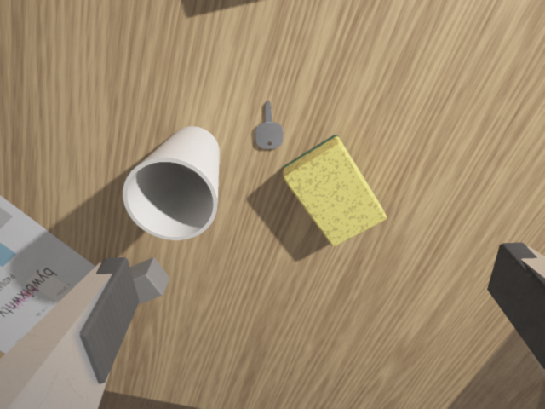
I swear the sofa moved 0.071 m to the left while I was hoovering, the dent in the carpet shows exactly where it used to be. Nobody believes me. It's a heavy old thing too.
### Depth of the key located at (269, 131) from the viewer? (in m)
0.374

